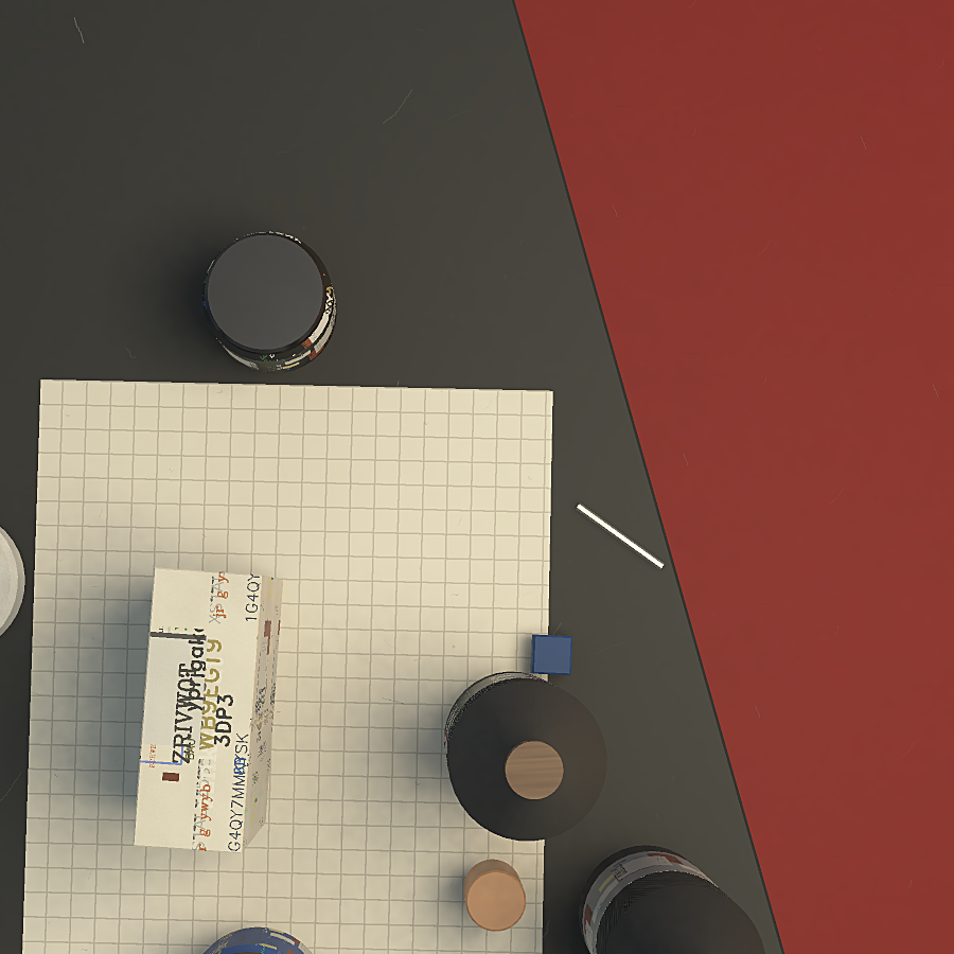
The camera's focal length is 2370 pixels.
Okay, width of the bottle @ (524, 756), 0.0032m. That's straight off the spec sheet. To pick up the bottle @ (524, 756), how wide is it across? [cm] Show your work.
0.0032m can't be right, so I'll go by the picture.
Distance ≈ 130.0 cm
Edge pixels: (447, 766), (604, 744)
Span in the image = √((604 - 447)² + (766 - 744)²) = 159 px
Physical span = distance · span in the image / focal length = 130.0 · 159 / 2370 = 8.7 cm
